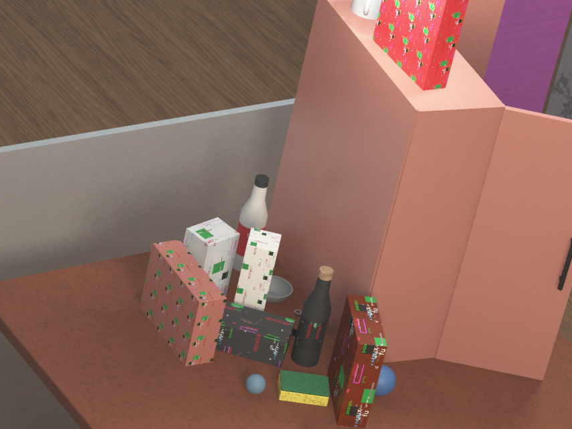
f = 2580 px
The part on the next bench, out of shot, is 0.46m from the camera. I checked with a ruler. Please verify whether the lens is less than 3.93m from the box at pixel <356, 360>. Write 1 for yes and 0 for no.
0
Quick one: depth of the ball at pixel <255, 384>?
The ball at pixel <255, 384> sits about 5.32m away.
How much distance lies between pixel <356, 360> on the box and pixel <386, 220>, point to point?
About 0.3m.
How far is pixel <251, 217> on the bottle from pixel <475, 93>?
0.65m
